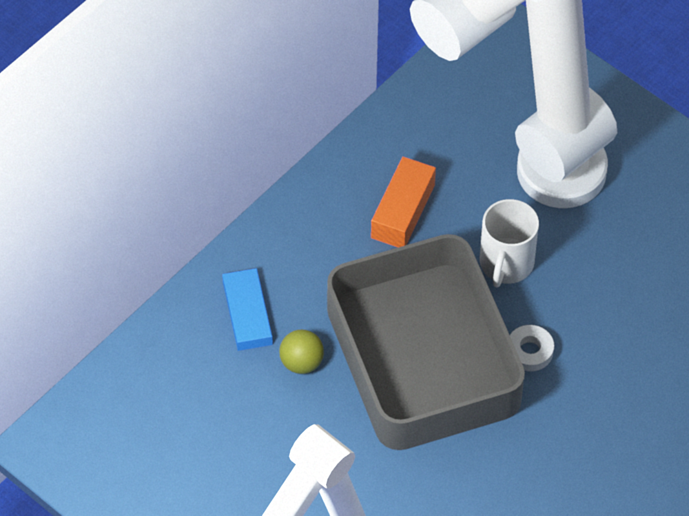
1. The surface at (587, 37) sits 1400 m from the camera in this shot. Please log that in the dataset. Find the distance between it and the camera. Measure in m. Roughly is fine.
1400 m can't be right. It looks like about 5.6 m.
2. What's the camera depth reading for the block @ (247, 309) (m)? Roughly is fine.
4.4 m
